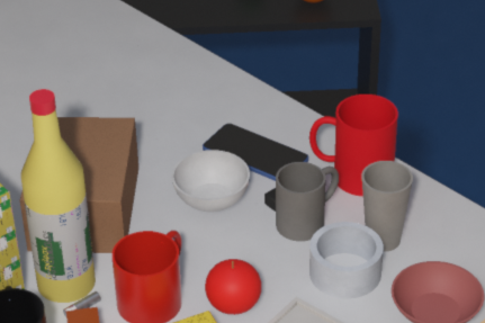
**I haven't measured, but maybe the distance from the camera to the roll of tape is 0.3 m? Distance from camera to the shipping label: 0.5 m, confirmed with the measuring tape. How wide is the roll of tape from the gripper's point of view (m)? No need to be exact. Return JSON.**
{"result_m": 0.1}

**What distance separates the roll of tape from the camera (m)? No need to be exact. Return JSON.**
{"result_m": 1.8}

